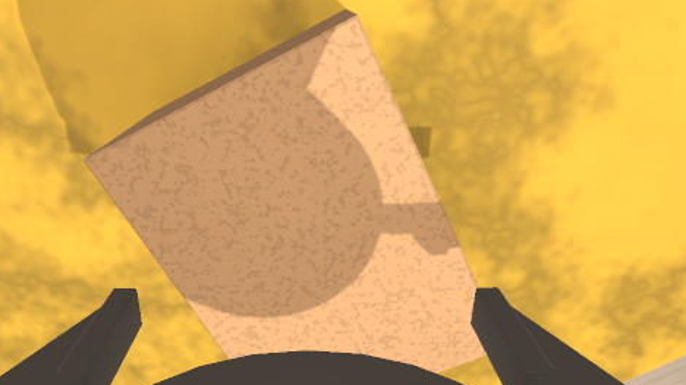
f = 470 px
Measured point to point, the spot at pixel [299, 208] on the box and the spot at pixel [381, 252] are 0.028 metres apart.
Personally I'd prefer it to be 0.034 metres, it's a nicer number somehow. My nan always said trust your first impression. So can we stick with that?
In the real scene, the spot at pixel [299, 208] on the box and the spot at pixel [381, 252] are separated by 0.028 metres, point to point.
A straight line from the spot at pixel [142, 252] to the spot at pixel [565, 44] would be 0.192 metres long.
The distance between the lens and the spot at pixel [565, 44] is 0.178 metres.
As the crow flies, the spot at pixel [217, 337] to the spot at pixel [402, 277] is 0.063 metres.
